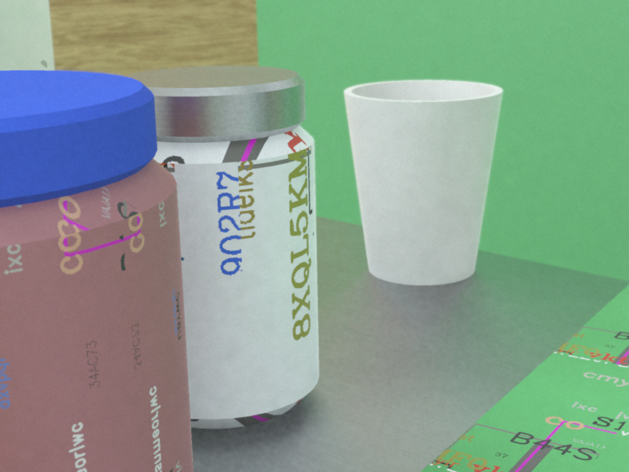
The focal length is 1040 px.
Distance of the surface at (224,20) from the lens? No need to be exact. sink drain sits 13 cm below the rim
Approximately 329 cm.
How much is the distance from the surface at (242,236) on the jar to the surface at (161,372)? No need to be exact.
roughly 9 cm
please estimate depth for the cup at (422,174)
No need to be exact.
The camera is 42 cm from the cup at (422,174).
